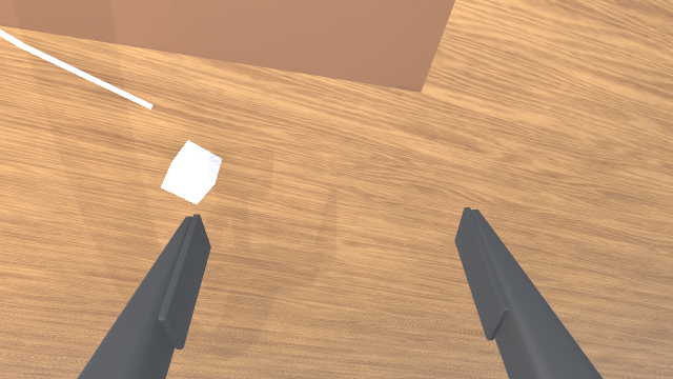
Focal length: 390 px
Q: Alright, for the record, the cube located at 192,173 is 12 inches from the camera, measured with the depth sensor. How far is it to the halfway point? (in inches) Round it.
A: 6 inches
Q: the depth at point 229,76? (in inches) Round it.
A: 11 inches
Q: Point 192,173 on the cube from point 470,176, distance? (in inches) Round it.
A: 9 inches
